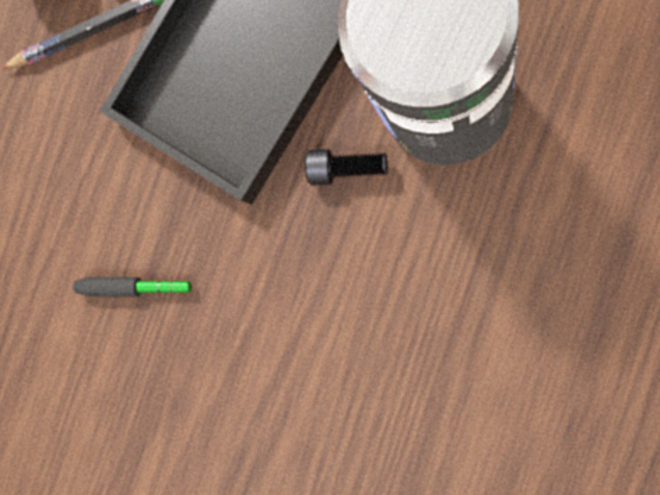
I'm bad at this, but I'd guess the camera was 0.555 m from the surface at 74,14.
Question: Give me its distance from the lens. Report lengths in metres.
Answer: 0.445 m

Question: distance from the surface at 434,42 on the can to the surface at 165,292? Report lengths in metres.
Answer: 0.217 m

